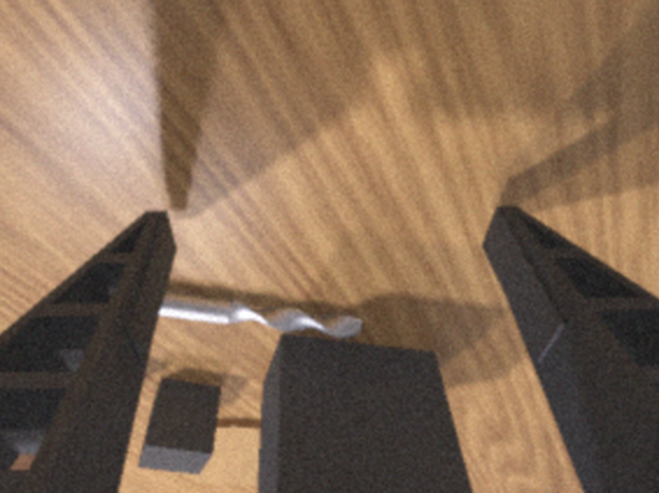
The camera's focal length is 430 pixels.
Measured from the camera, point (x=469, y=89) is 95 millimeters away.
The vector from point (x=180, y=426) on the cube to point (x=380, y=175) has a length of 134 millimeters.
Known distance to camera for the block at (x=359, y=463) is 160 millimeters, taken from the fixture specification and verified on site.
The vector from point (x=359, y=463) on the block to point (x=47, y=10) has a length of 162 millimeters.
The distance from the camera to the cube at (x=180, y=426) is 197 millimeters.
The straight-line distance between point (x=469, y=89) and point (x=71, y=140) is 104 millimeters.
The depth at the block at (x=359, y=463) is 160 millimeters.
